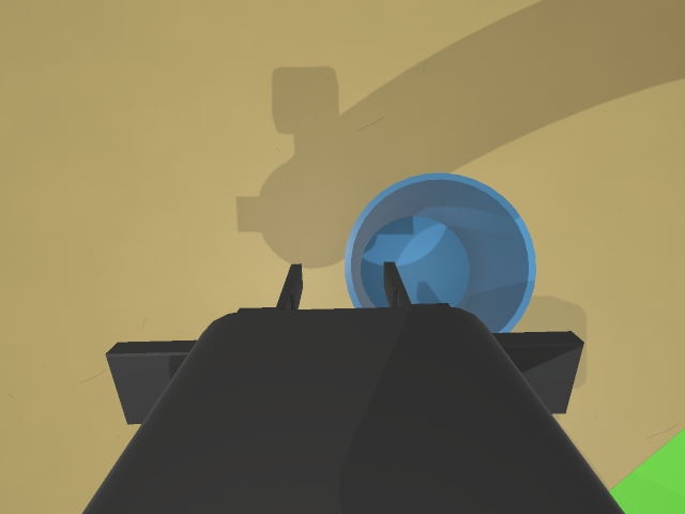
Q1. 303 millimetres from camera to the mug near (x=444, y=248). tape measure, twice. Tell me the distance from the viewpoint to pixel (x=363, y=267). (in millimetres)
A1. That's 309 millimetres.

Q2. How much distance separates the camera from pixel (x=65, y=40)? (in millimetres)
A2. The camera is 357 millimetres from pixel (x=65, y=40).

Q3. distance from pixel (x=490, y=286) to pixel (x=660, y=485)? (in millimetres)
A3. 1310 millimetres

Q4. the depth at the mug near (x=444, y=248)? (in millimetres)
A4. The camera is 303 millimetres from the mug near (x=444, y=248).

